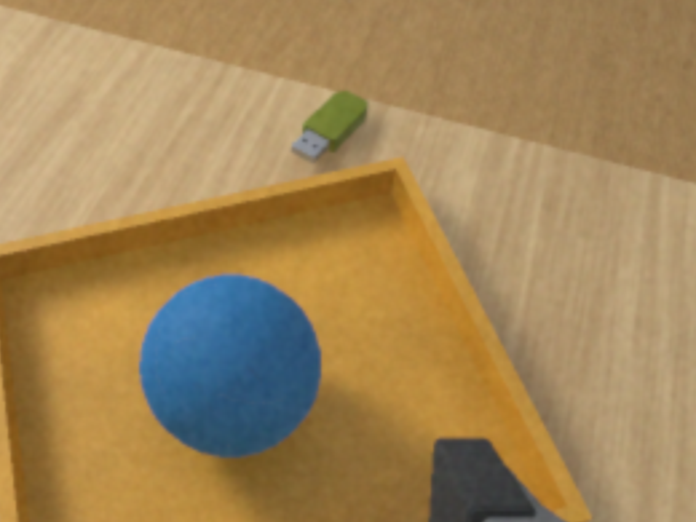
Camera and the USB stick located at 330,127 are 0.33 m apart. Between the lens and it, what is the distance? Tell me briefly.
Using the given value, 0.33 m.
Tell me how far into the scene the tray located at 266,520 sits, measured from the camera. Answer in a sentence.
It's 0.232 m away.
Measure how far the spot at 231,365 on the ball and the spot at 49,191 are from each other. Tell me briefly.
0.152 m
